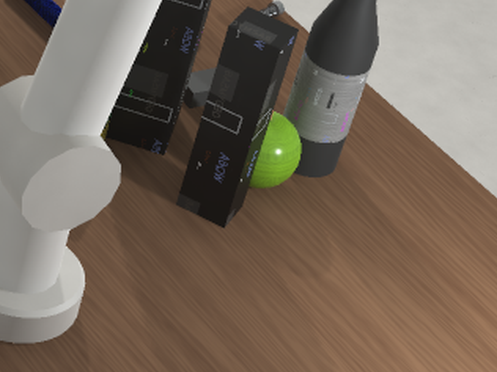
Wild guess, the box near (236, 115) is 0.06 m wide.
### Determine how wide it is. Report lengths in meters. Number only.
0.05

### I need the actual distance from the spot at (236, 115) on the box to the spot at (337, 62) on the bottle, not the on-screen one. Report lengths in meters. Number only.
0.13

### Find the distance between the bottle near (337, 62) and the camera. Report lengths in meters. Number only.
1.68

